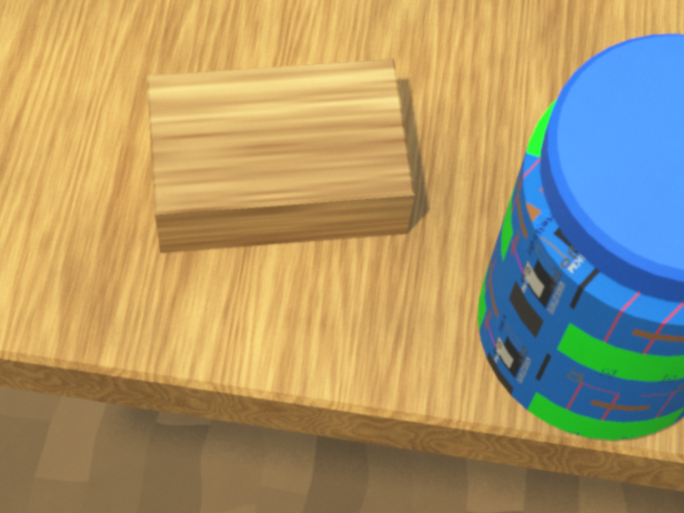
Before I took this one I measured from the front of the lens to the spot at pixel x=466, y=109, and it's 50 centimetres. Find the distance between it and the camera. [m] 0.5
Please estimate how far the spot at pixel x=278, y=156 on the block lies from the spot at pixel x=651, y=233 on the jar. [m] 0.143
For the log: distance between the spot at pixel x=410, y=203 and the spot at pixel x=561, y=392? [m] 0.079
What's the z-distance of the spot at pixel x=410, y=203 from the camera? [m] 0.458
